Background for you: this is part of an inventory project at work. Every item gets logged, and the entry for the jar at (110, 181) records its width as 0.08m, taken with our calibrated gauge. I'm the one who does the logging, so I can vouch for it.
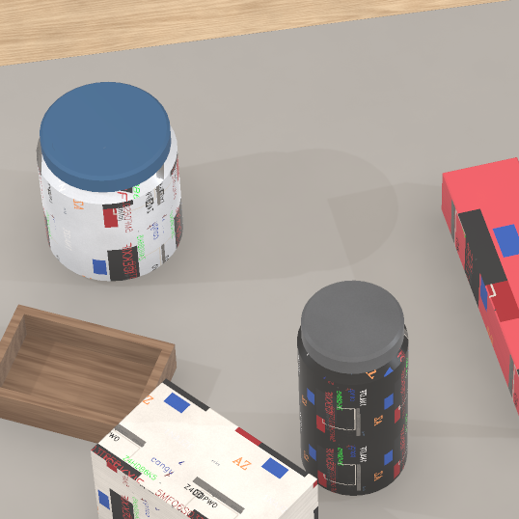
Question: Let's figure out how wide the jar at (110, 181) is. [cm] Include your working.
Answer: Actual size: about 8.0 cm, as given
There's nothing to calculate: the width is 8.0 cm.
